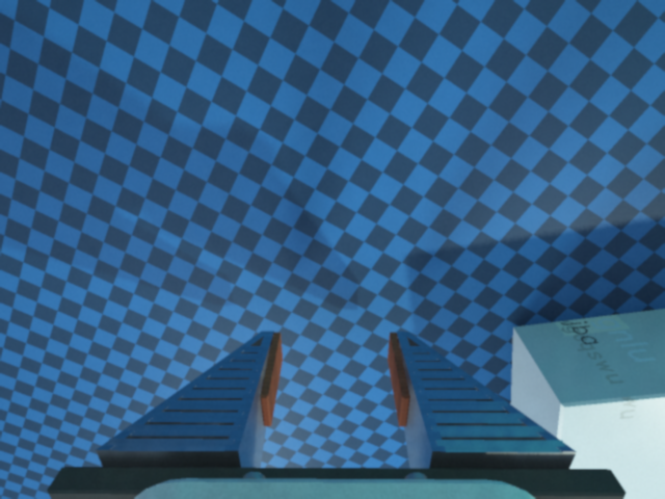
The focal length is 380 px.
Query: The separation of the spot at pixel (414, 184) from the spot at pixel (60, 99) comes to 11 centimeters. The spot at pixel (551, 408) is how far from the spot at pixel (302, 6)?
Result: Straight line: 13.9 centimeters.
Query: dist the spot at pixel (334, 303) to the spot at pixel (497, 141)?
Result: I get 7.7 centimeters.
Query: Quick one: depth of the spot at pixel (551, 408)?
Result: The depth is 12 centimeters.
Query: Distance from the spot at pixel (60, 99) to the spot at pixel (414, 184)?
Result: It comes to 11 centimeters.
